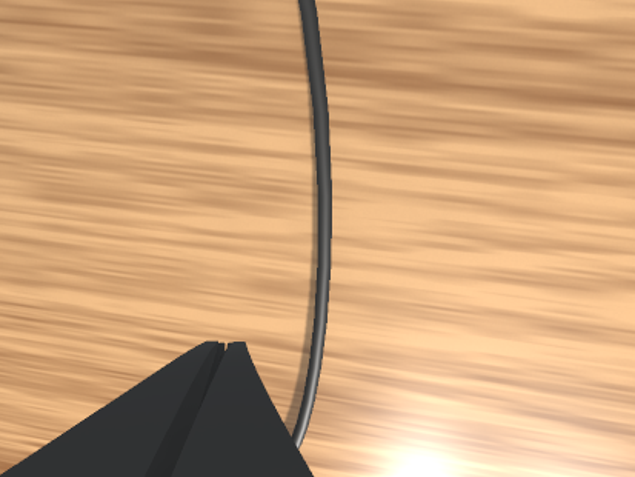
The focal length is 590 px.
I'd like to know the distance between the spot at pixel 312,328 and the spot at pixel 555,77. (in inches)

5.1

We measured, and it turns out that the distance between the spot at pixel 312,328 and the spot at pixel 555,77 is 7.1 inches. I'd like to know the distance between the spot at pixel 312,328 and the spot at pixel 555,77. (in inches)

7.1

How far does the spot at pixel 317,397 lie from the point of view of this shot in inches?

14.1

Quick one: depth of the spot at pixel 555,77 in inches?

10.1

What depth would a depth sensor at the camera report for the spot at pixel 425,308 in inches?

12.5

